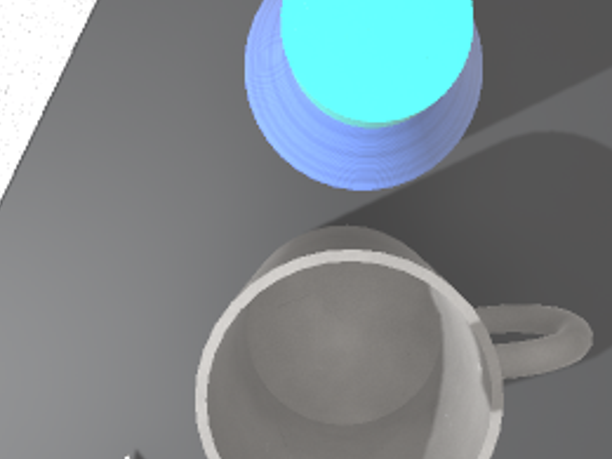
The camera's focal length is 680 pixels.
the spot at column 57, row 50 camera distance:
105.6 cm.
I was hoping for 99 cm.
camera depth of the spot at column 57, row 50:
105.6 cm.
